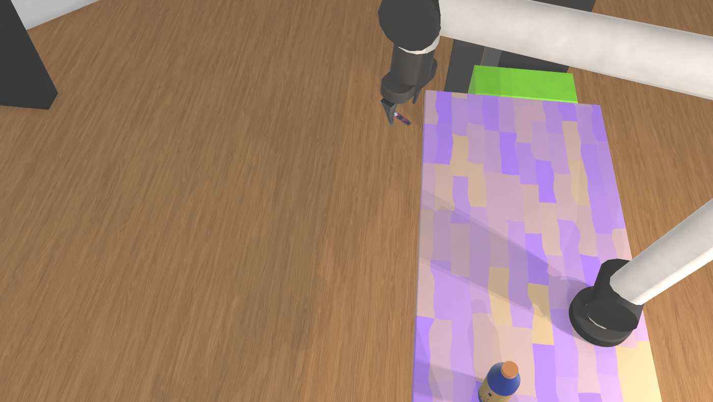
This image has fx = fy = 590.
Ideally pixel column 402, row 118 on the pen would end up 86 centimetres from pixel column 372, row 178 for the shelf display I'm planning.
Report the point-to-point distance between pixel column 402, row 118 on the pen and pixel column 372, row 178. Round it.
119 centimetres
